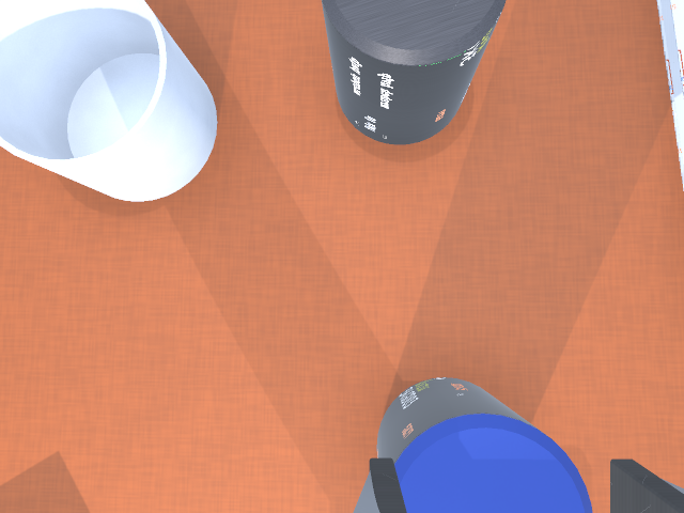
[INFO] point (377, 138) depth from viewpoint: 30 centimetres
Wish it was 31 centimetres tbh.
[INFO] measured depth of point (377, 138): 30 centimetres
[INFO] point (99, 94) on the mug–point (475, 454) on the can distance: 28 centimetres
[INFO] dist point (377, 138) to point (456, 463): 18 centimetres
